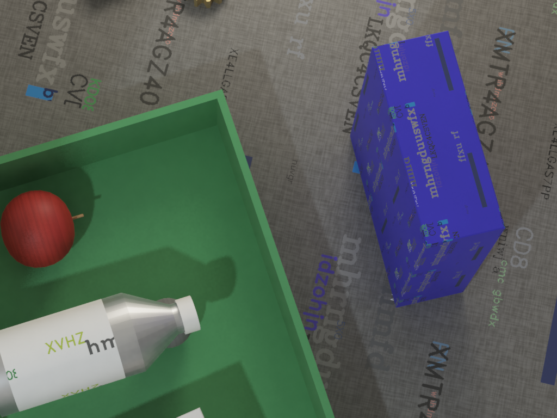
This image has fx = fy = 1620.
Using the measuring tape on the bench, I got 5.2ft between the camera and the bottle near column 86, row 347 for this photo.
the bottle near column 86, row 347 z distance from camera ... 5.2ft
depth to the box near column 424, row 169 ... 4.9ft
